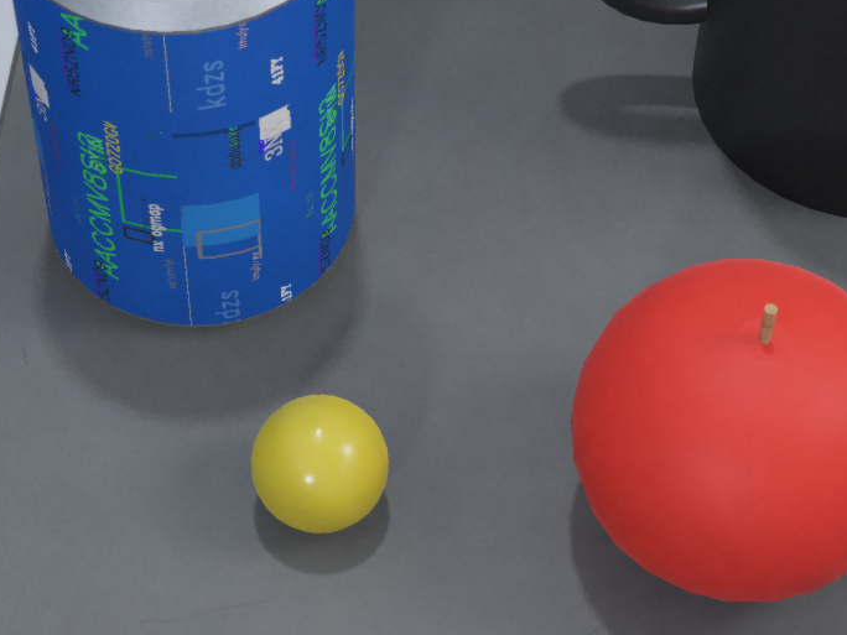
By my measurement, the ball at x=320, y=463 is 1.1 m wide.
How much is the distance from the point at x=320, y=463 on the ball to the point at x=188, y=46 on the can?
around 3.7 inches
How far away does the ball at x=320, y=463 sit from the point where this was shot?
around 20.2 inches
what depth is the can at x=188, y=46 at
around 19.2 inches
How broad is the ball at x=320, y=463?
I think there's been a mix-up: it looks like 1.1 inches, not 1.1 m.
